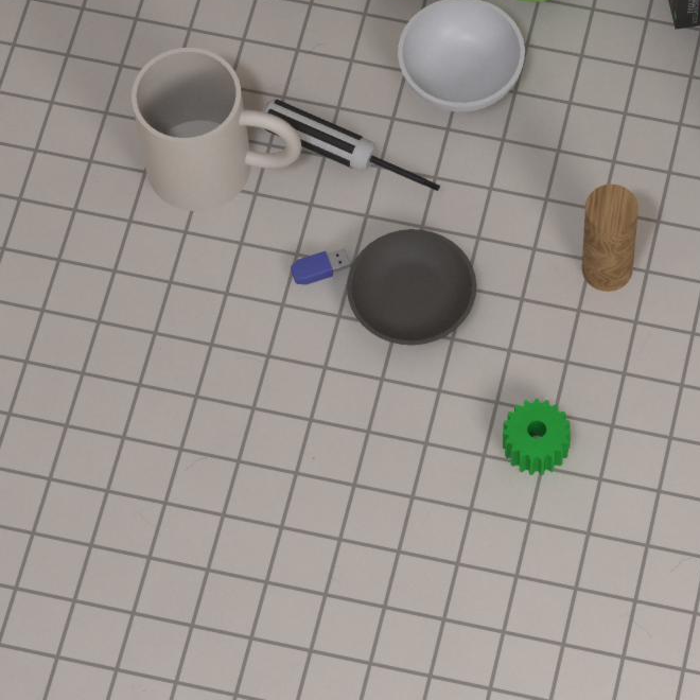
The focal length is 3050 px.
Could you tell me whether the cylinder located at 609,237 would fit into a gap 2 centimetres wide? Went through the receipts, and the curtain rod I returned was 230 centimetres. no
